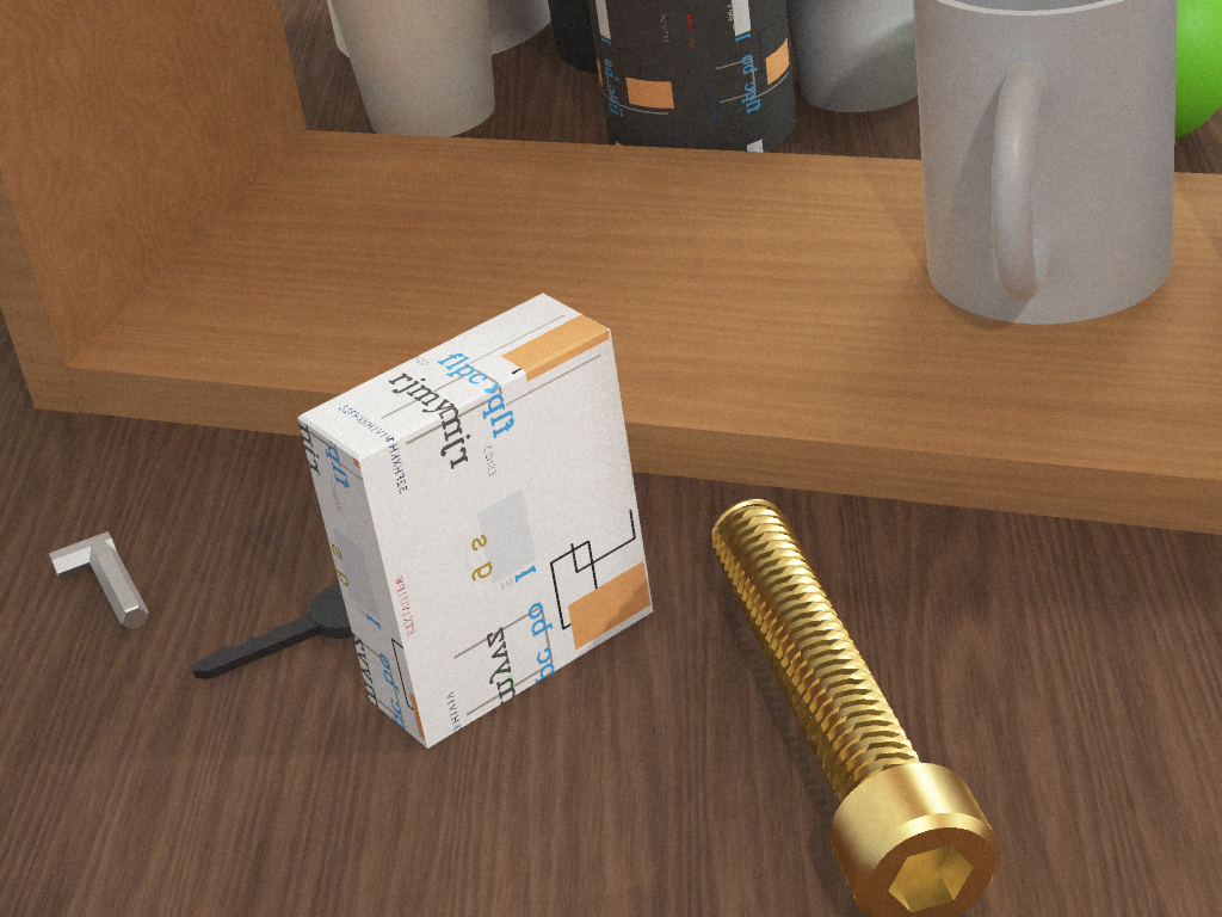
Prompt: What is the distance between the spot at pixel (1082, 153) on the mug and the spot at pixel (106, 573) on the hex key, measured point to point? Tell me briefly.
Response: approx 28.1 cm

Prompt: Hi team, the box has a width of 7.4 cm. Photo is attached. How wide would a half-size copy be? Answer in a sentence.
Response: That comes to 3.7 cm.

